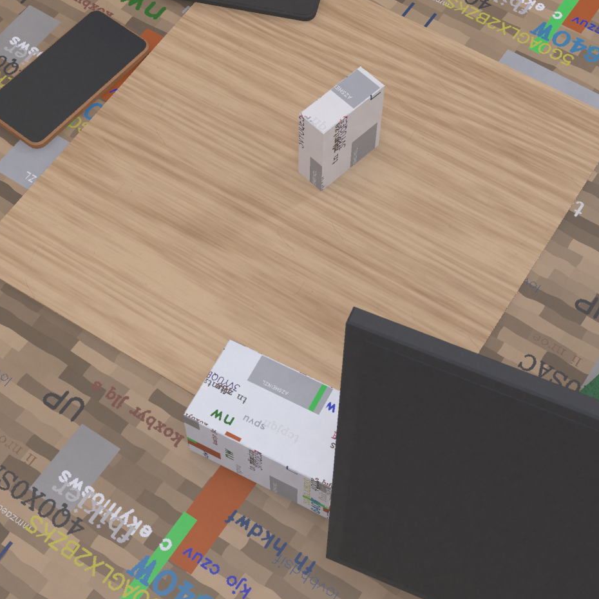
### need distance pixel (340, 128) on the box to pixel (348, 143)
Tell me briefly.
It's about 32 millimetres.

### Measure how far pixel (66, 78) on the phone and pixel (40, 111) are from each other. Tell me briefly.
Around 41 millimetres.

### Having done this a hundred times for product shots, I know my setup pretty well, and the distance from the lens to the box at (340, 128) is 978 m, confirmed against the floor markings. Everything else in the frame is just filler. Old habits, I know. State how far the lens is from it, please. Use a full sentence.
It looks closer to 978 millimetres, so I'd double-check that 978 m.

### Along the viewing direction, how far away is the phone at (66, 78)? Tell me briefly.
I'd estimate 1083 millimetres.

